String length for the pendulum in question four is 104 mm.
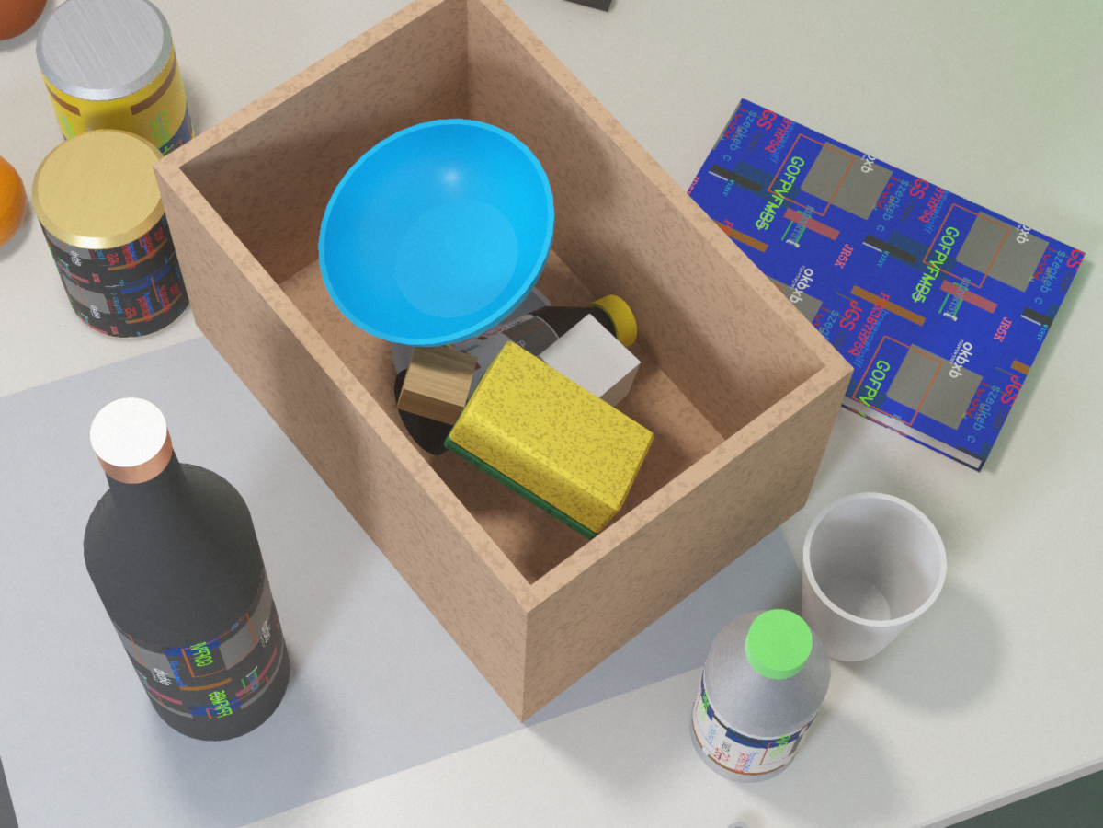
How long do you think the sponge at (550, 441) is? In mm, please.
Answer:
Approximately 89 mm
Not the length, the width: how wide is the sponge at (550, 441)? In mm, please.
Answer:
Approximately 62 mm
